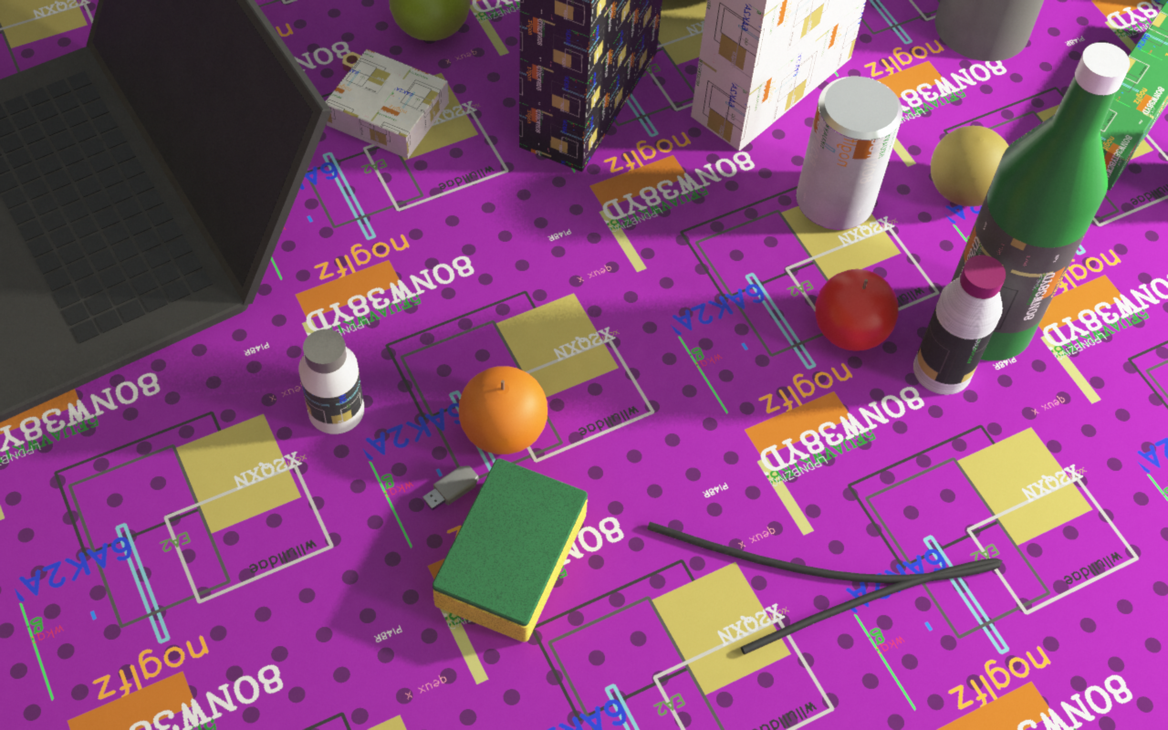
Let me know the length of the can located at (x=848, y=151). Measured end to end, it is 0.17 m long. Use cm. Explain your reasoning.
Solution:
Real span = 17.0 cm (from the question)
No estimate is needed, so the answer is 17.0 cm.
